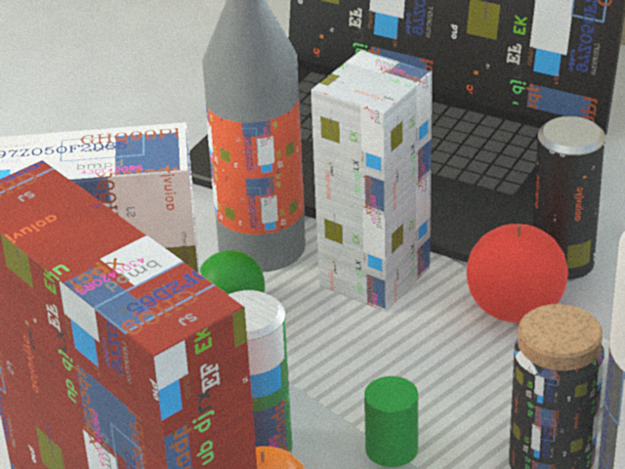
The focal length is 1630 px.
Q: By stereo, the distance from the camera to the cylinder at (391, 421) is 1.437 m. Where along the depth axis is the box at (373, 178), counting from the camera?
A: 1.561 m
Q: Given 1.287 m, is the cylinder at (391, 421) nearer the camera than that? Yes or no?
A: No
